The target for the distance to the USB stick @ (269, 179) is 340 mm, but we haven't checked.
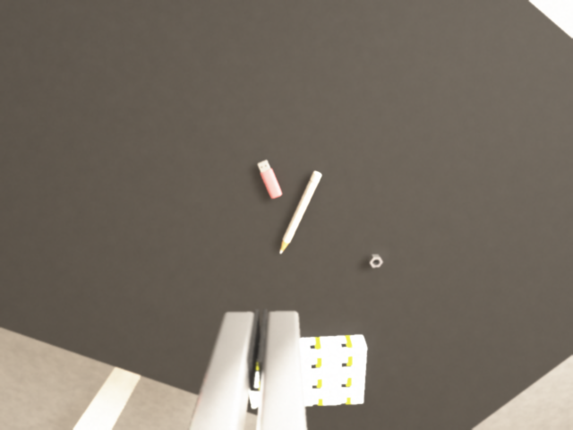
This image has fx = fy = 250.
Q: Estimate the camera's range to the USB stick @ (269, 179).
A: Approximately 316 mm
